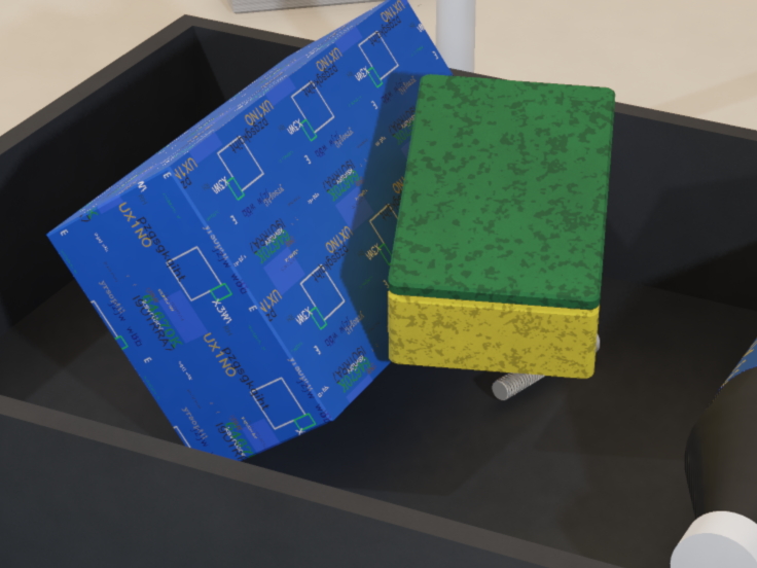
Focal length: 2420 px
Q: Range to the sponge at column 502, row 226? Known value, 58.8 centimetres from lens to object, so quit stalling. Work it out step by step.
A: Distance from the camera = 58.8 cm (given)
Answer: 58.8 cm
